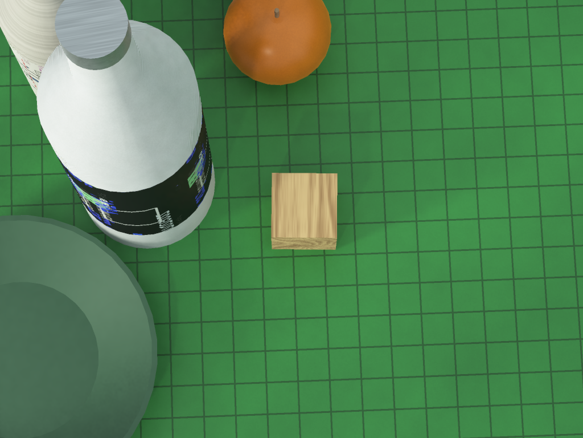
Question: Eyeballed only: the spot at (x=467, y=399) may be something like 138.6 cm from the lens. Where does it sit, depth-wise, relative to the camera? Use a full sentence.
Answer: The camera sees the spot at (x=467, y=399) at a depth of 103.6 cm.

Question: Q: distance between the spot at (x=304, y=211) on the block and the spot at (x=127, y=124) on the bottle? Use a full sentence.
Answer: A straight line from the spot at (x=304, y=211) on the block to the spot at (x=127, y=124) on the bottle would be 20.1 cm long.

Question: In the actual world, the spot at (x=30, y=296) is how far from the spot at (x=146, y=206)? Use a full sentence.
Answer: In the real scene, the spot at (x=30, y=296) and the spot at (x=146, y=206) are separated by 13.4 cm, point to point.

